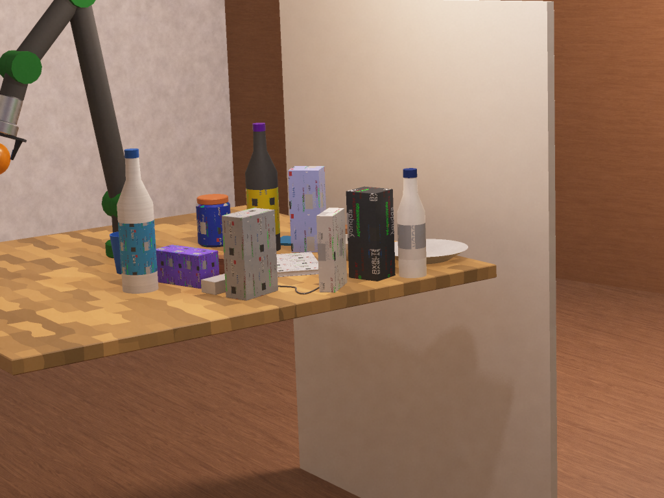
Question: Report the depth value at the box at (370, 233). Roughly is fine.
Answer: Around 3.1 m.

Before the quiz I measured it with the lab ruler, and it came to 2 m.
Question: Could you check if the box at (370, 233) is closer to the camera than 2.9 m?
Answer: Yes.

